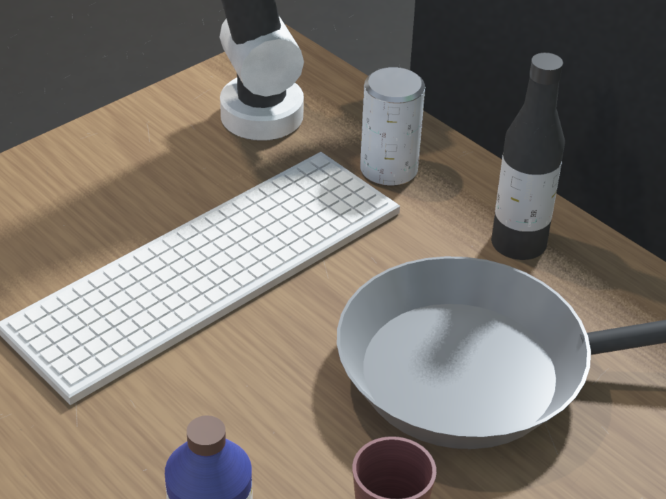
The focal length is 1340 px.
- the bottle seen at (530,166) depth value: 1.3 m
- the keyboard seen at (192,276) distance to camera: 1.4 m
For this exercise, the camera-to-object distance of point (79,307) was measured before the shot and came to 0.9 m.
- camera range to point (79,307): 0.9 m
